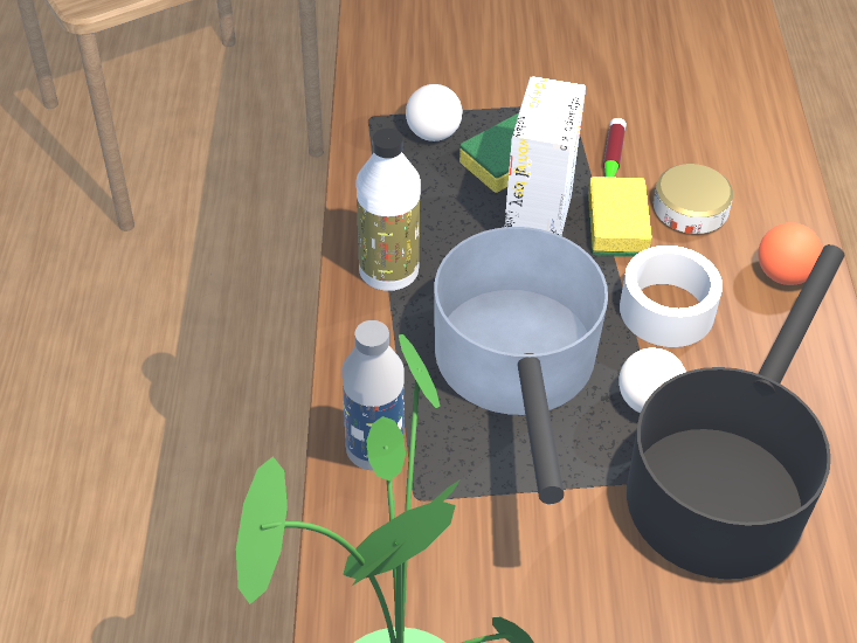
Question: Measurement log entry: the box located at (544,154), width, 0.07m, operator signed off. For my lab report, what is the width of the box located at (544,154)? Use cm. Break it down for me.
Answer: True size = 7.0 cm (as stated)
So the width is 7.0 cm.
